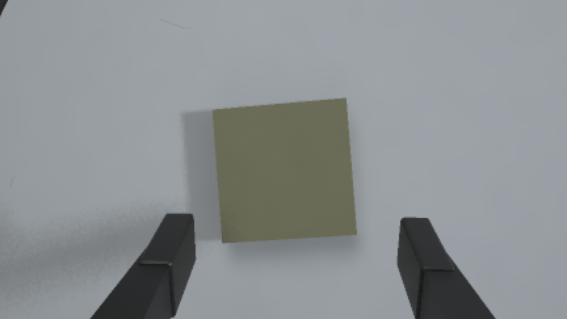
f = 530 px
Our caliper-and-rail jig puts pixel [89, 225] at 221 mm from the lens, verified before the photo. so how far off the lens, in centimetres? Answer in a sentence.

No need to estimate: it's 22.1 cm.

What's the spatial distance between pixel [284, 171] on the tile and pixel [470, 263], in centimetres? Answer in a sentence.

It comes to 8 cm.

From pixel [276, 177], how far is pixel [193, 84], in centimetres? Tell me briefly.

5.2 cm

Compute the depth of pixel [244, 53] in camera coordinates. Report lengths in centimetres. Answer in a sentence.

It's 21.4 cm away.

